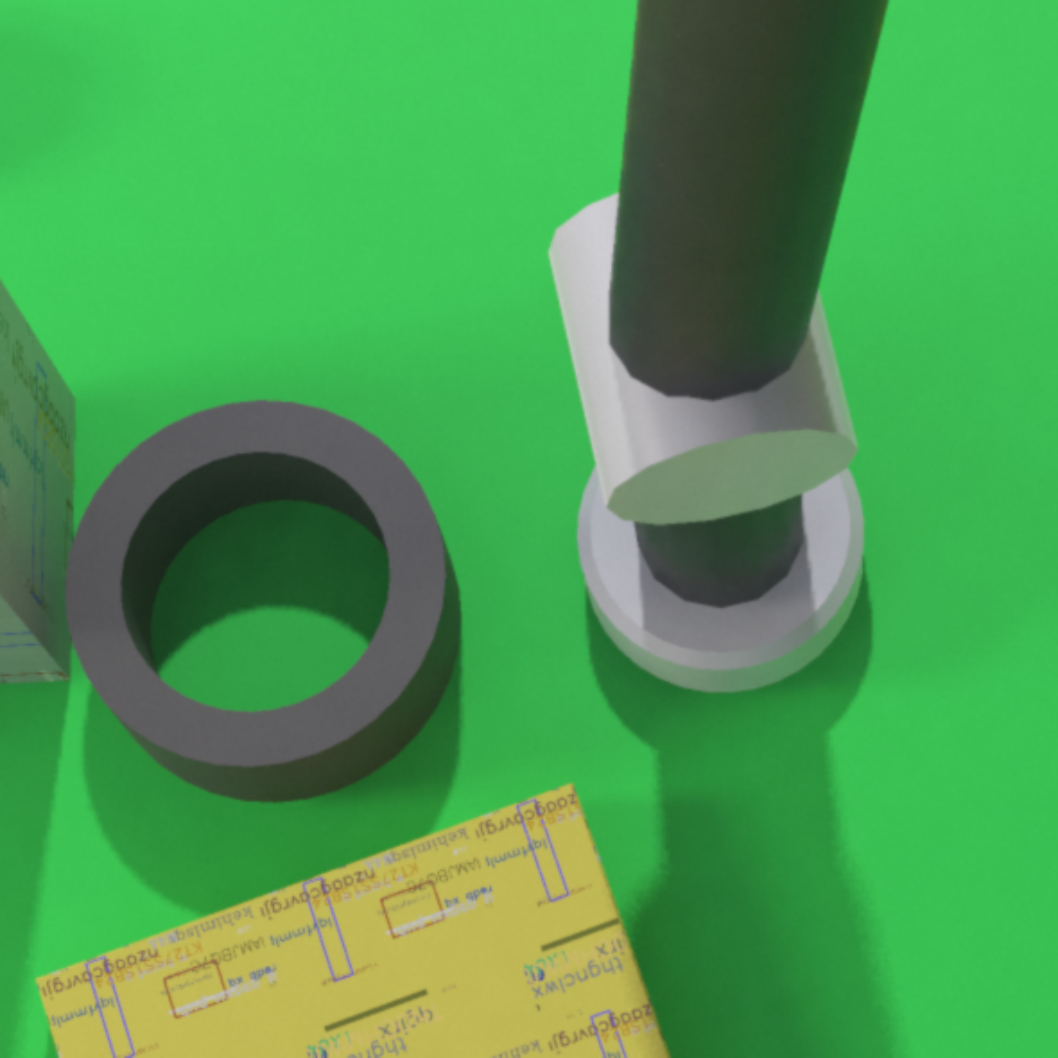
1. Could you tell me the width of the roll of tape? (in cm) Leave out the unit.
10.6
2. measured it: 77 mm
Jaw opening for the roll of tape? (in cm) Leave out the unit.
7.7
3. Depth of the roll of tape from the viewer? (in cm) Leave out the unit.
76.6
